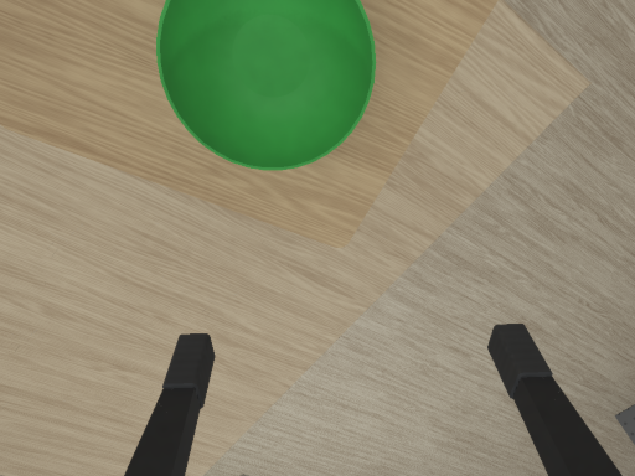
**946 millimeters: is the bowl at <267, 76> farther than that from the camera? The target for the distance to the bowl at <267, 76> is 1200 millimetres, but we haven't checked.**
no

